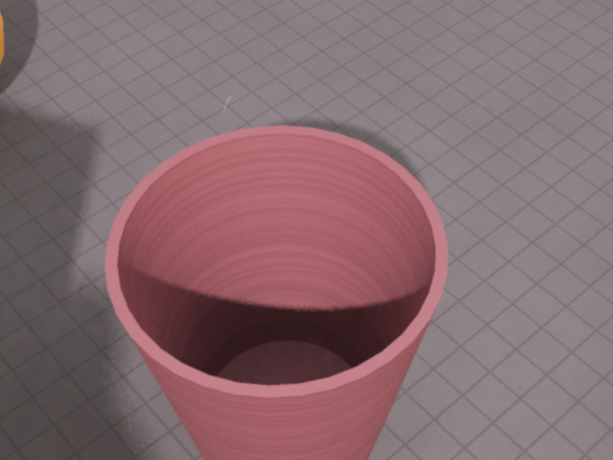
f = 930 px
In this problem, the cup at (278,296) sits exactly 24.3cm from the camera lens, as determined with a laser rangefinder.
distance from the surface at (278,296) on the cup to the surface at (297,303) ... 0.6cm
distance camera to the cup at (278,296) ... 24.3cm
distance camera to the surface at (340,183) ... 21.3cm
